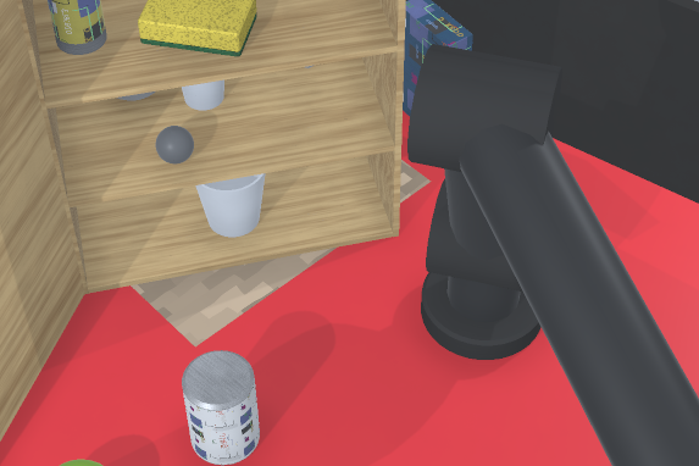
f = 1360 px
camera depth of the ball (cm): 150
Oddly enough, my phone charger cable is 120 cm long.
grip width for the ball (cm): 4
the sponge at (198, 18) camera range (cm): 143
